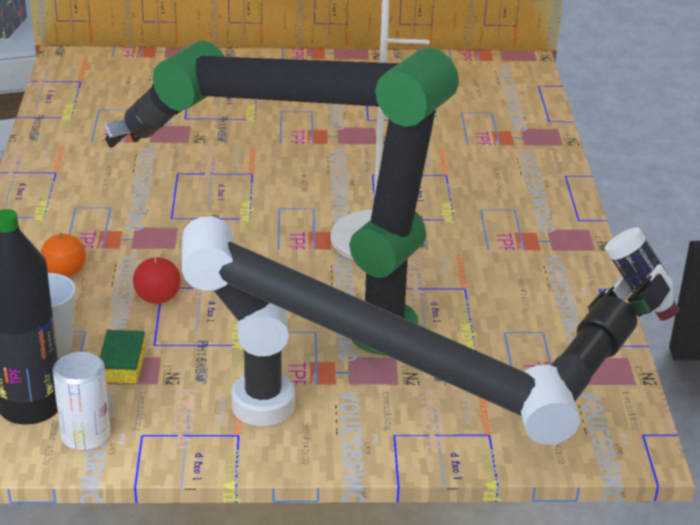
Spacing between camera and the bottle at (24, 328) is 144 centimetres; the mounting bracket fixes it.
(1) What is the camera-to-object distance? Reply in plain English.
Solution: The depth is 144 centimetres.
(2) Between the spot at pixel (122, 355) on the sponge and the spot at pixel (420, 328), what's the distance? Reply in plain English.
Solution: It comes to 38 centimetres.
